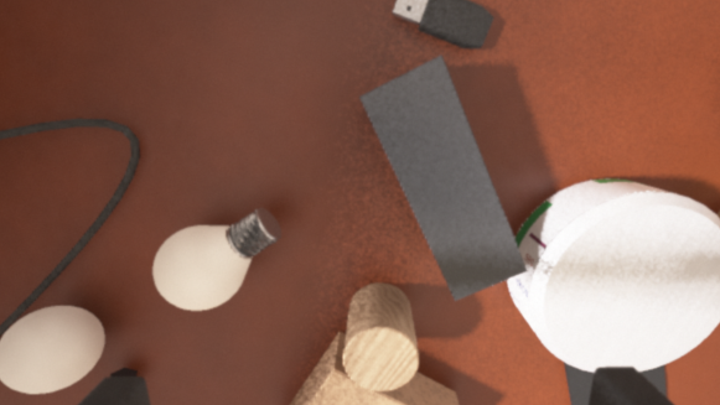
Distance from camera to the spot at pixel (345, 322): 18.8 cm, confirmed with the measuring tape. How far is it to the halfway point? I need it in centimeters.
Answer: 9.4cm
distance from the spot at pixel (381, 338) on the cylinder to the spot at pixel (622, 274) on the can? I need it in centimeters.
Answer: approx. 10.1cm
